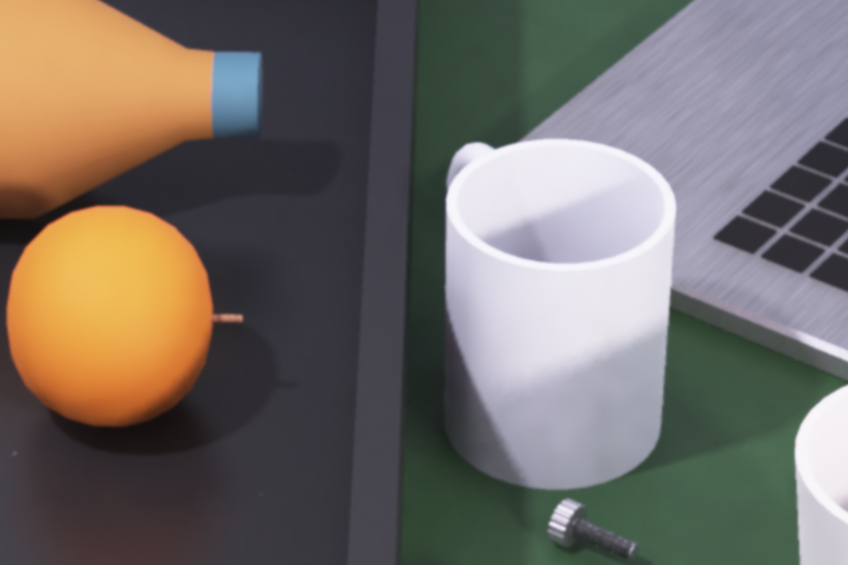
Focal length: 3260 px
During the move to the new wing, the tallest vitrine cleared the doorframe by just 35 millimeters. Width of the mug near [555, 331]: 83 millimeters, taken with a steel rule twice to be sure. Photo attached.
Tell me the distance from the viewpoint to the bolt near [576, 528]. Roughly 1209 millimeters.
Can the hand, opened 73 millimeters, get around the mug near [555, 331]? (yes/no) No.
